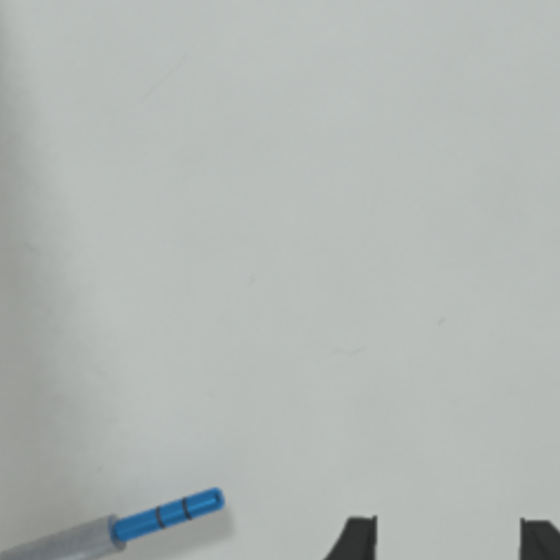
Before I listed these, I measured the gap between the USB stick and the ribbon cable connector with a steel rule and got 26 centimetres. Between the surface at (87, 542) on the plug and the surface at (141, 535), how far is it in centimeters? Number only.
1.4
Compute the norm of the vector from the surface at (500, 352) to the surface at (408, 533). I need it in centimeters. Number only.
5.6
